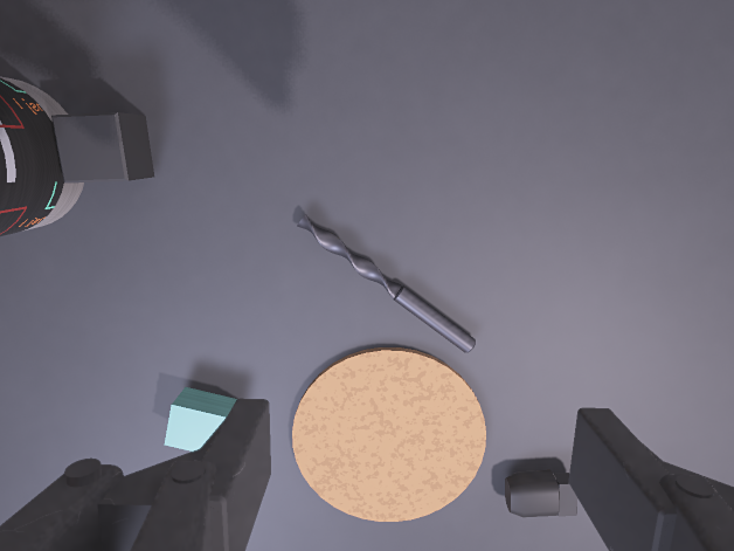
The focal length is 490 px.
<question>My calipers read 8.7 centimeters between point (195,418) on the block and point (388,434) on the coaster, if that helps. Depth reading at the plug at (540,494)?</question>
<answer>approx. 22.6 centimeters</answer>
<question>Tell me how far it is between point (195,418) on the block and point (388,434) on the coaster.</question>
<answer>8.7 centimeters</answer>
